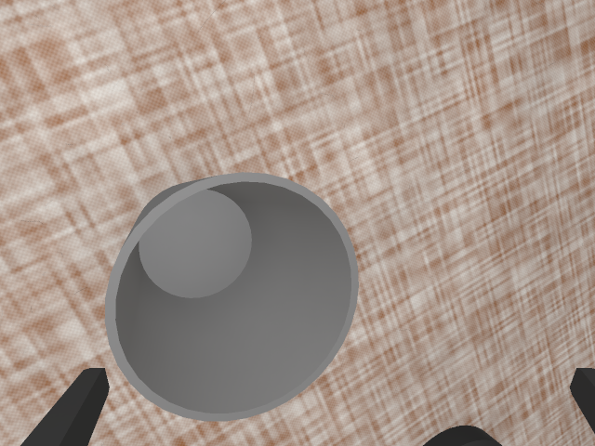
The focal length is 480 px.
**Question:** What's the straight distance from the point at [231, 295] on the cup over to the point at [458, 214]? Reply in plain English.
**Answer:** Roughly 152 millimeters in a straight line.

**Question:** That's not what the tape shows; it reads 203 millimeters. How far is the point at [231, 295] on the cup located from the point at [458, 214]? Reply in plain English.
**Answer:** That's given as 203 millimeters.

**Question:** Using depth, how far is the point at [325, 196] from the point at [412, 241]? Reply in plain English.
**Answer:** I get 88 millimeters.

